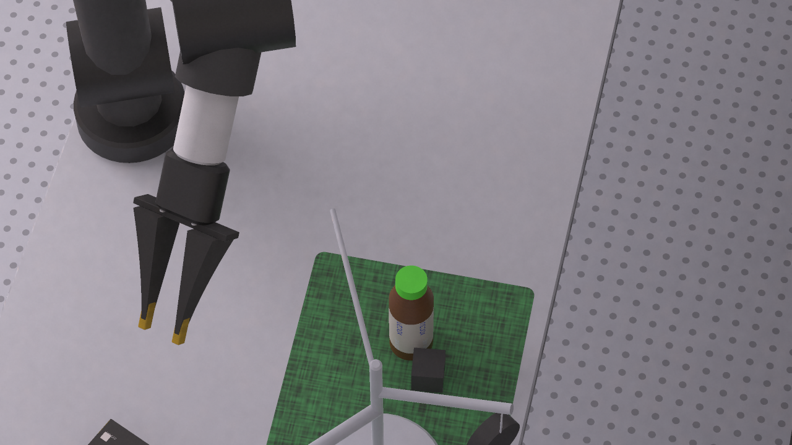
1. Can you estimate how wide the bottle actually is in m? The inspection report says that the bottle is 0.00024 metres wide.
That 0.00024 metres doesn't fit this picture. I'd estimate 0.04 metres.
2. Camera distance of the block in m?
2.12 metres.
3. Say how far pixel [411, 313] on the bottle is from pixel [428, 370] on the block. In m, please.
0.07 metres.
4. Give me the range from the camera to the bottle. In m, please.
2.08 metres.
